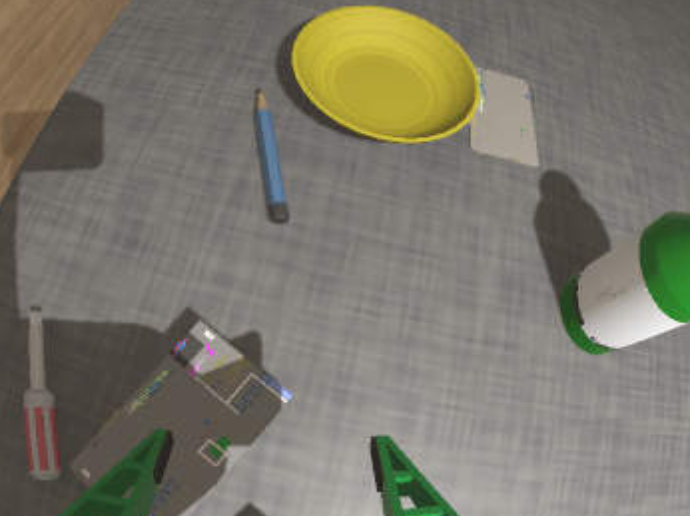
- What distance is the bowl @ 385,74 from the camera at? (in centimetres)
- 30.4 centimeters.
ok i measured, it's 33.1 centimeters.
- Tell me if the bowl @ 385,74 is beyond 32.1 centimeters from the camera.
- Yep.
